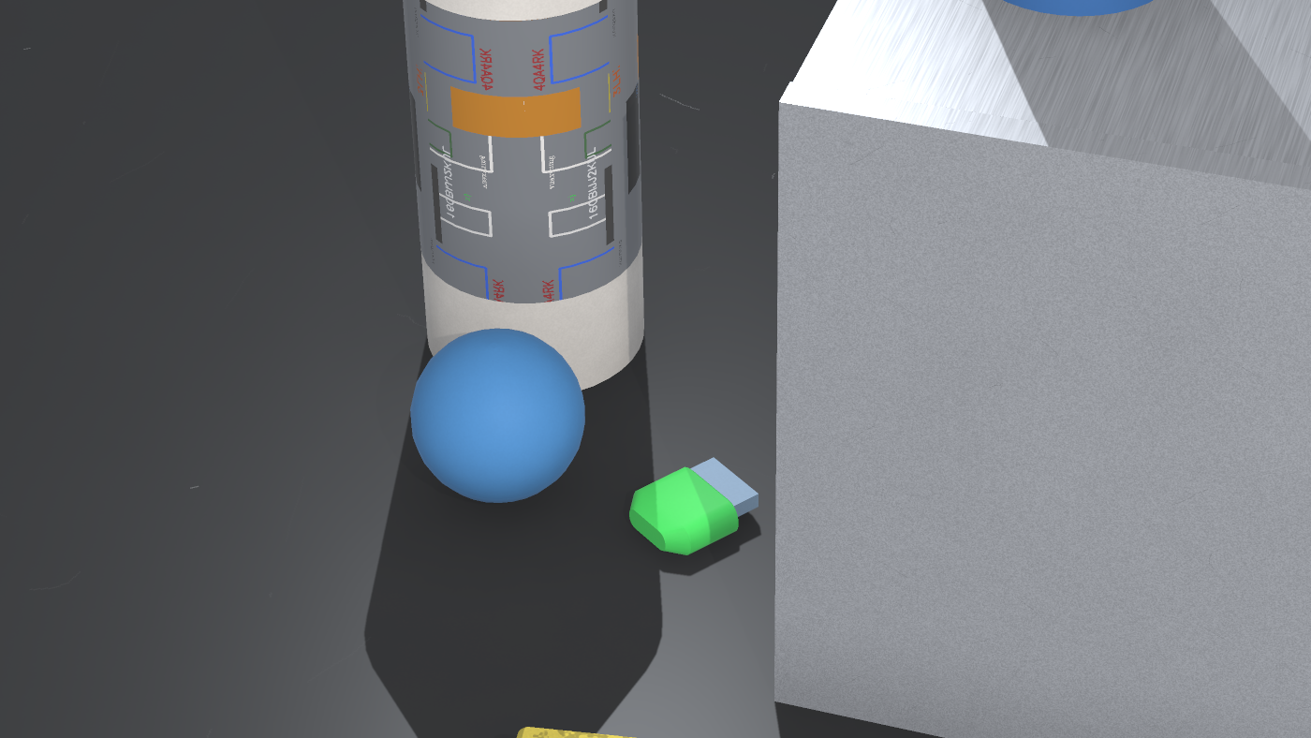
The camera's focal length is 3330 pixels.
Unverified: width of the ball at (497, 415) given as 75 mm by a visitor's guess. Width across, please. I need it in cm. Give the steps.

Distance ≈ 107.0 cm
Edges: (411, 415), (584, 415)
Apparent span = 584 - 411 = 173 px
Physical span = distance × apparent span / focal length = 107.0 × 173 / 3330 = 5.6 cm
